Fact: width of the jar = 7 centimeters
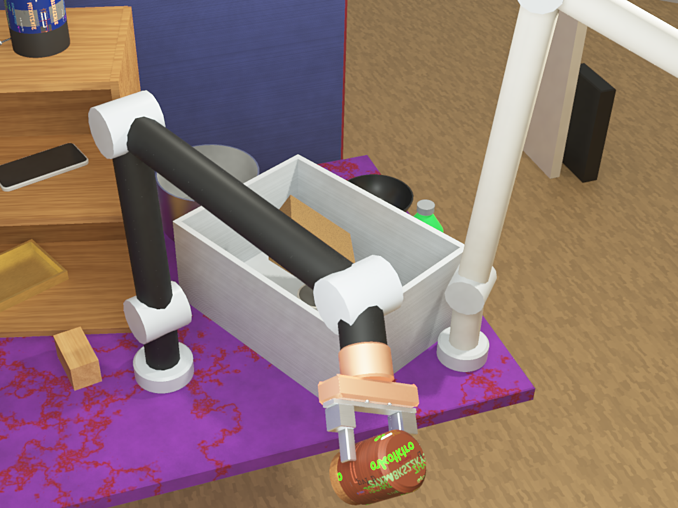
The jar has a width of 7 centimeters.
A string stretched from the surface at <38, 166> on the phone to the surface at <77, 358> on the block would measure 33.7 centimeters.
